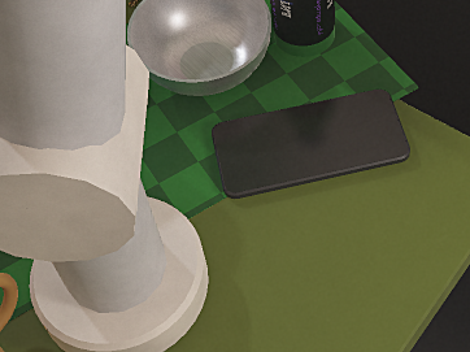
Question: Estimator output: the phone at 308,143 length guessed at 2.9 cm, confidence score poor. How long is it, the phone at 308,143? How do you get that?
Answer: Distance from the camera ≈ 75.8 cm
Endpoints: (217, 163), (400, 123)
Size in the image = sqrt((400 - 217)^2 + (163 - 123)^2) = 187 px
Focal length ≈ 900 px
True size = distance from the camera * size in the image / focal length = 75.8 * 187 / 900 = 15.7 cm
